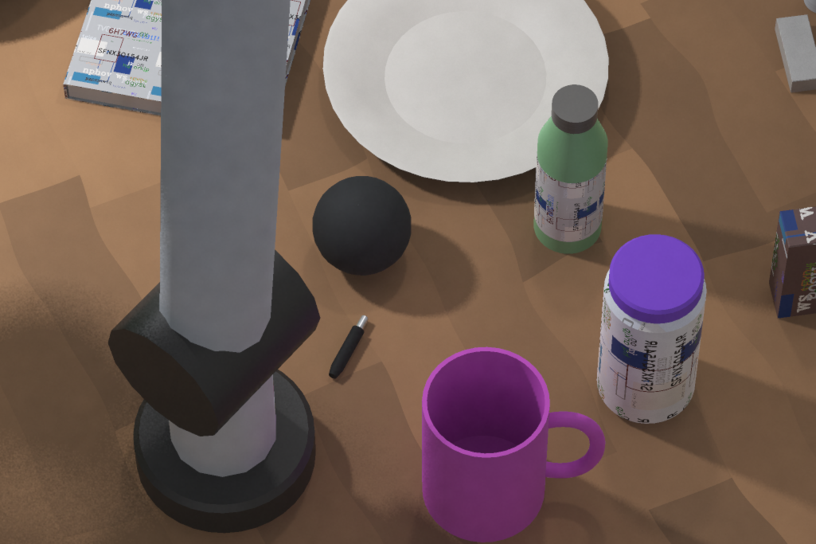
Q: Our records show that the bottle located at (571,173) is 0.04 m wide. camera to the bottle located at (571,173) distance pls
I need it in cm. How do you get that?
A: True size = 4.0 cm (your figure)
Endpoints: (536, 167), (605, 171)
Size in pixels = sqrt((605 - 536)**2 + (171 - 167)**2) = 69 px
Focal length ~ 3640 px
Depth = focal length * true size / size in pixels = 3640 * 4.0 / 69 = 211.0 cm
